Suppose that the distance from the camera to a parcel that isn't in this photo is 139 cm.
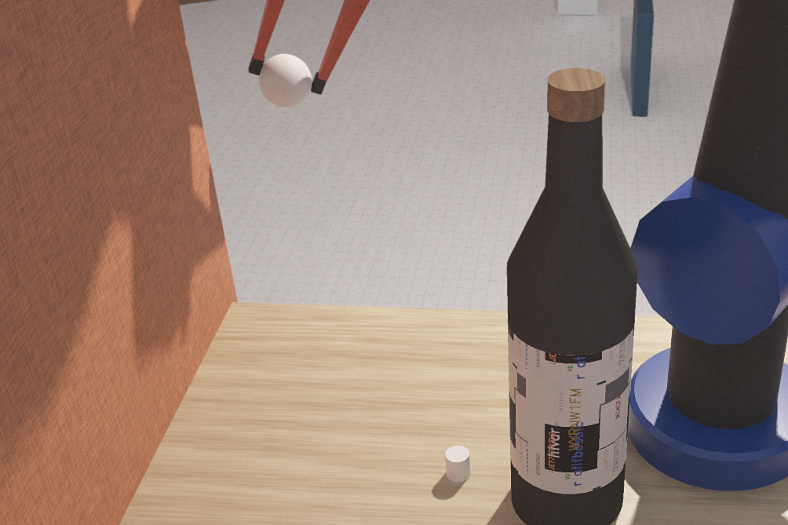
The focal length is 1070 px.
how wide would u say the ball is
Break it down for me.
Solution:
Distance ≈ 86.2 cm
Opposite edges: (258, 80), (311, 80)
Size in pixels = 311 − 258 = 53 px
Physical size = distance × size in pixels ÷ focal length = 86.2 × 53 ÷ 1070 = 4.3 cm
